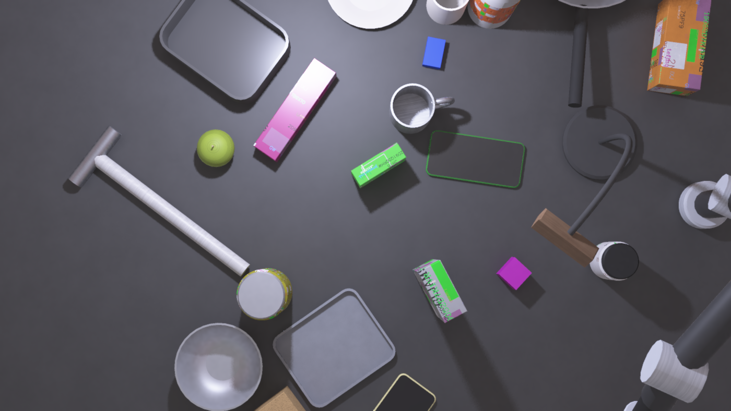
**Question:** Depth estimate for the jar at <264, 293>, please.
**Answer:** 1.63 m.

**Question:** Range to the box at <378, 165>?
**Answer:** 1.7 m.

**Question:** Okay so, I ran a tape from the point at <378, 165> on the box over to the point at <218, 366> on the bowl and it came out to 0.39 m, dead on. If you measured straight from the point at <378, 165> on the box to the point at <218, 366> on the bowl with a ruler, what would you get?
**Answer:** 0.39 m.

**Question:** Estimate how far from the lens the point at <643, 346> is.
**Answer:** 1.61 m.

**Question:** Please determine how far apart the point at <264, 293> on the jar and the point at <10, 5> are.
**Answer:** 0.61 m.

